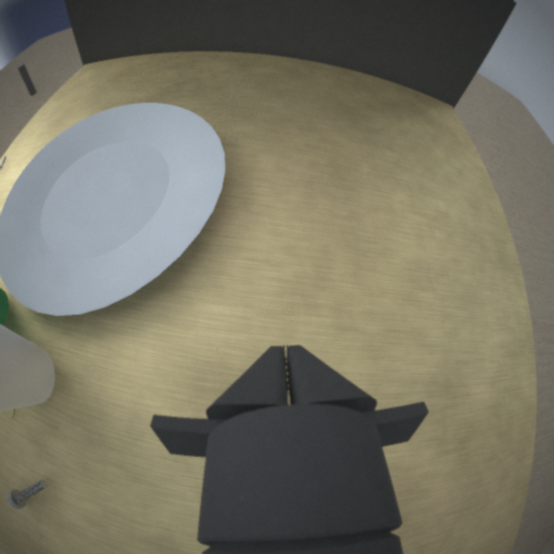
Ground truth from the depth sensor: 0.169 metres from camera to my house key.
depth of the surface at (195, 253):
0.22 metres
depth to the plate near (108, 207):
0.224 metres
